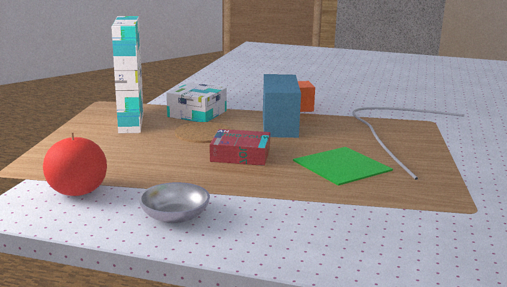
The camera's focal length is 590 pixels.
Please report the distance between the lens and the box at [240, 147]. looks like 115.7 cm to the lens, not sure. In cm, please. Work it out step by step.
True span ~ 8.7 cm
Edge pixels: (210, 145), (269, 149)
Span in the image = sqrt((269 - 210)**2 + (149 - 145)**2) = 59 px
Distance from the camera = focal length * true span / span in the image = 590 * 8.7 / 59 = 87.0 cm
